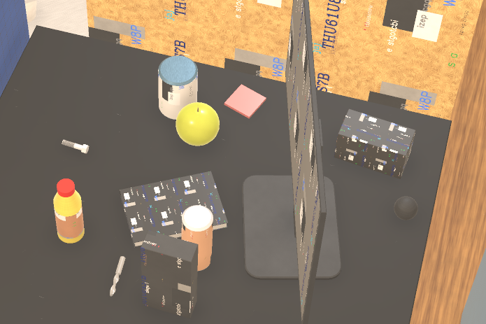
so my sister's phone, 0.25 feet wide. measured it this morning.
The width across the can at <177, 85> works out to 0.2 feet.
